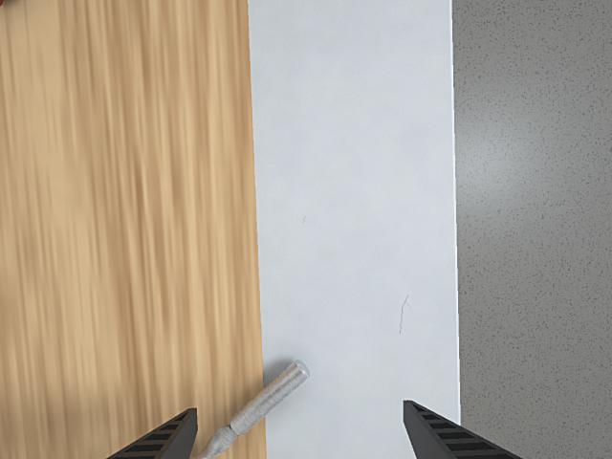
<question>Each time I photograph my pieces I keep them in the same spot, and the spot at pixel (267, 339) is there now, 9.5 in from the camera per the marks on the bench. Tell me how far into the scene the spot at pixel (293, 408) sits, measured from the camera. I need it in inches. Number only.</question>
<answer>9.7</answer>
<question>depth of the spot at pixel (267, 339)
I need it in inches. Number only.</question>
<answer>9.5</answer>
